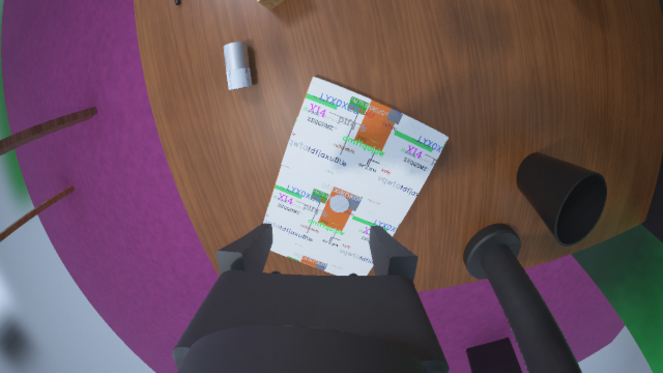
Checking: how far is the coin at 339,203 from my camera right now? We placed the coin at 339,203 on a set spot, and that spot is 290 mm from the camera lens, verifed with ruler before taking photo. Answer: 290 mm
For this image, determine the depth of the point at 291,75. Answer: roughly 251 mm
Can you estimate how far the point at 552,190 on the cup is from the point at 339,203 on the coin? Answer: roughly 237 mm
